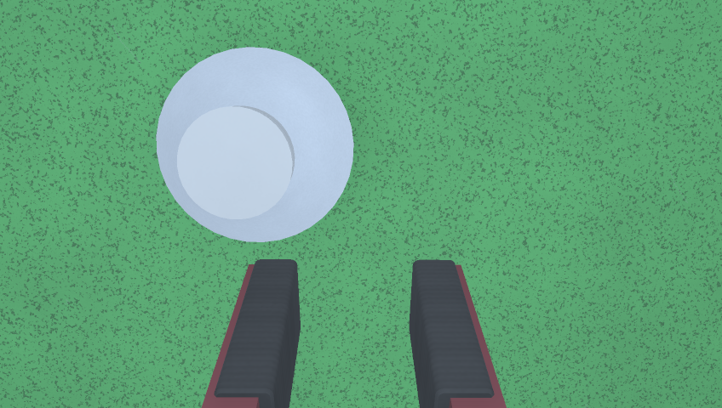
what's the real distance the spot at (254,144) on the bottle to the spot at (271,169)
roughly 0.8 centimetres
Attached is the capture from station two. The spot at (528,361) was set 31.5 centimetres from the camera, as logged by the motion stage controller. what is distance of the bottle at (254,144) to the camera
roughly 13.5 centimetres
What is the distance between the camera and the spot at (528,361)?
31.5 centimetres
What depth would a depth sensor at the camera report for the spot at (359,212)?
roughly 29 centimetres
